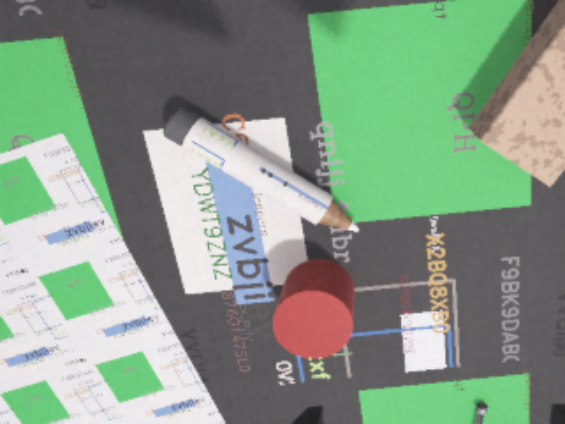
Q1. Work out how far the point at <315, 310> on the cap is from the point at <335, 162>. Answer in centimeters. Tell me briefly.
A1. Approximately 6.4cm.

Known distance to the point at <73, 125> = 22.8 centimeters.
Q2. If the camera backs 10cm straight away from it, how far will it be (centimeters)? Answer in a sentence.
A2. That would be 32.8cm.

